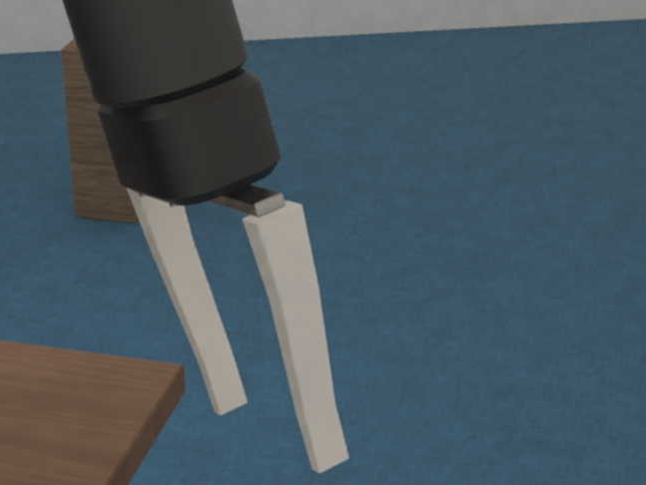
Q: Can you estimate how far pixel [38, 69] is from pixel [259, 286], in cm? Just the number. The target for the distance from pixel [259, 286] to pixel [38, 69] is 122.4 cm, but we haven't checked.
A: 127.4
